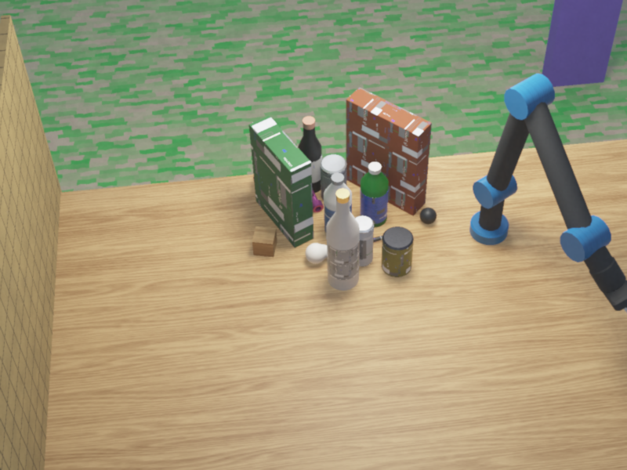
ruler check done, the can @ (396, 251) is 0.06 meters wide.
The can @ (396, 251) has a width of 0.06 meters.
